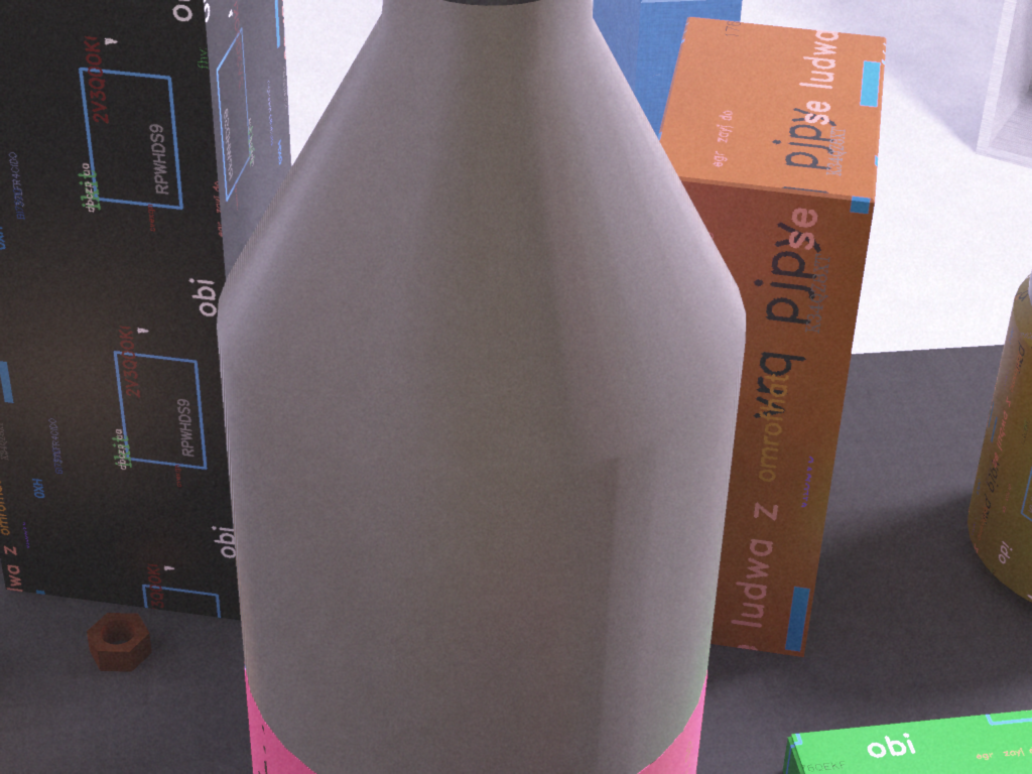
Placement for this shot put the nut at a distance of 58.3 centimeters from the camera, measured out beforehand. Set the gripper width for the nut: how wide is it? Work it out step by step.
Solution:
Distance ≈ 58.3 cm (as stated)
Edge pixels: (89, 642), (150, 642)
Span in the image = 150 - 89 = 61 px
Focal length ≈ 1990 px
Actual span = distance · span in the image / focal length = 58.3 · 61 / 1990 = 1.8 cm
